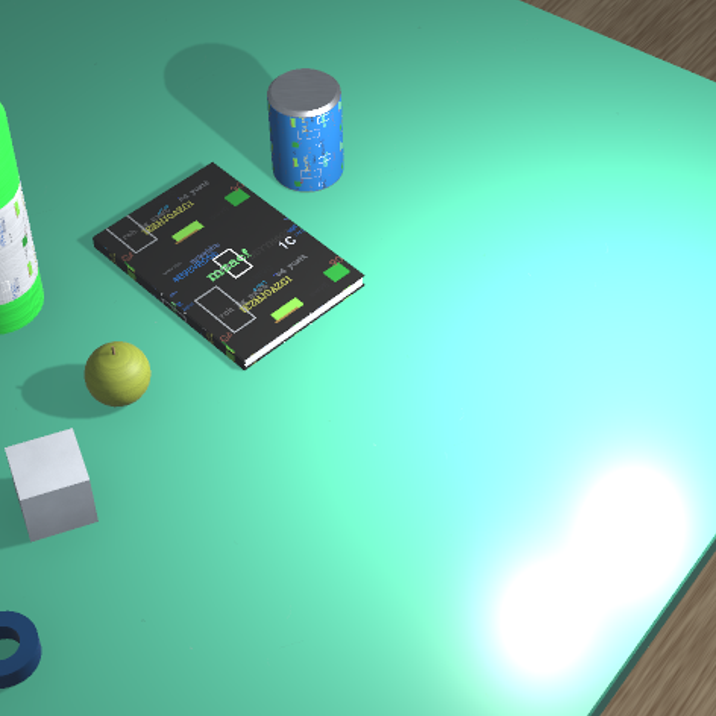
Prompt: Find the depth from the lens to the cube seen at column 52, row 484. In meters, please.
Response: 1.54

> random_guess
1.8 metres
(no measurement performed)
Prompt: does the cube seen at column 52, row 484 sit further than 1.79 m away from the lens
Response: No

